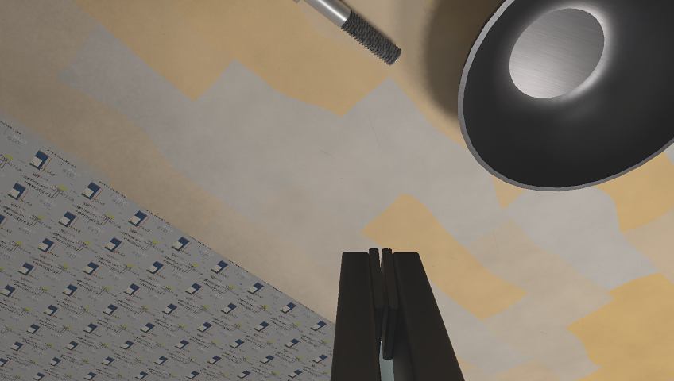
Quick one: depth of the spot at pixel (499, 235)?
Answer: 367 mm
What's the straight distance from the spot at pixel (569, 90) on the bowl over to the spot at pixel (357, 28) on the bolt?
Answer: 144 mm
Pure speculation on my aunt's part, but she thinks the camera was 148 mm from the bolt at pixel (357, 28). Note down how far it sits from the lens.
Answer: 254 mm
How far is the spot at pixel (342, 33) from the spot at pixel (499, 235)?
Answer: 209 mm
